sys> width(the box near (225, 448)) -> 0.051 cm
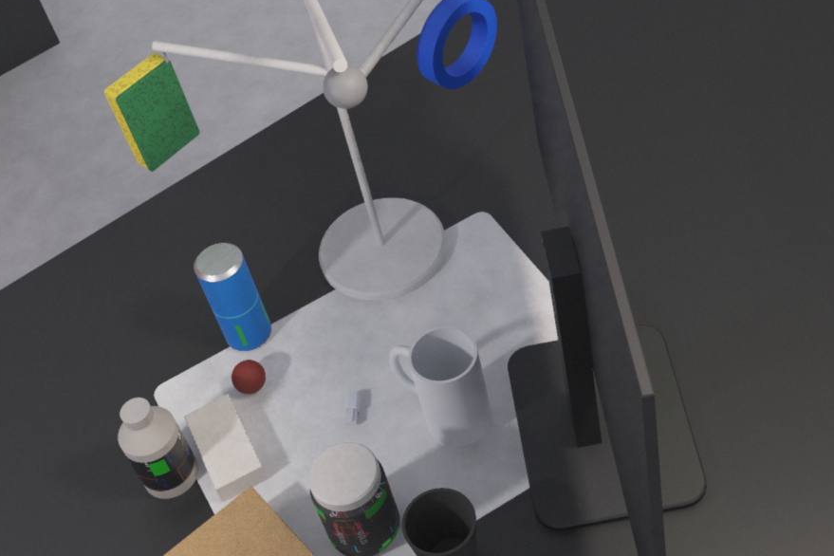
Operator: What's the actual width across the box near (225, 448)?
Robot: About 0.051 metres, going by the photo. Is 0.051 cm a typo?
